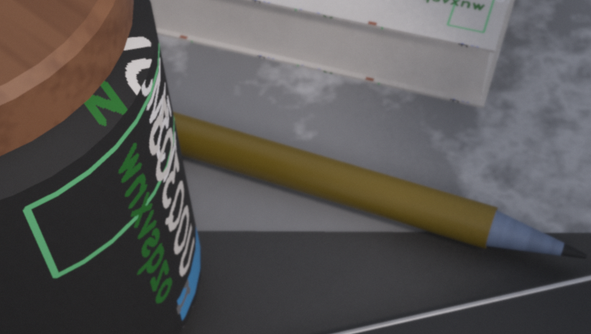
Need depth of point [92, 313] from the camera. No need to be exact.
0.2 metres
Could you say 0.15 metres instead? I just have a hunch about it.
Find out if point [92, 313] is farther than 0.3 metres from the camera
No
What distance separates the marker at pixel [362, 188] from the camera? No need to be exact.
0.26 metres
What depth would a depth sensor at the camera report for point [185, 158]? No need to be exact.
0.29 metres
